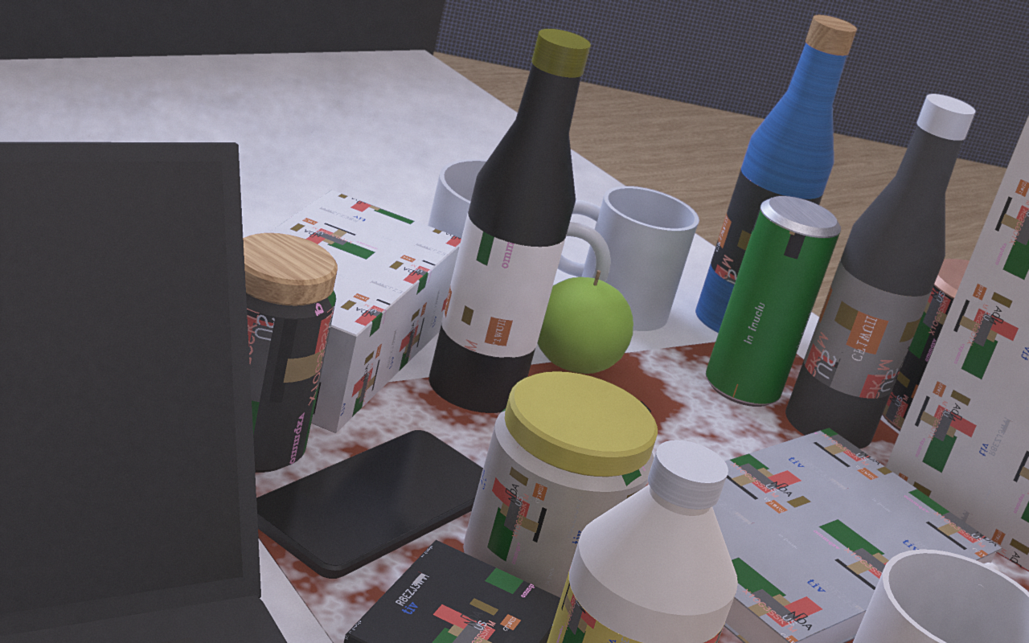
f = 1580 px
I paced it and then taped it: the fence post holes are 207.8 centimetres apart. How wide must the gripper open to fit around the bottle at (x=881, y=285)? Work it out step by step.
Depth ≈ 98.4 cm
Endpoints: (842, 253), (933, 286)
Size in the image = √((933 - 842)² + (286 - 253)²) = 97 px
Physical size = depth × size in the image / focal length = 98.4 × 97 / 1580 = 6.0 cm
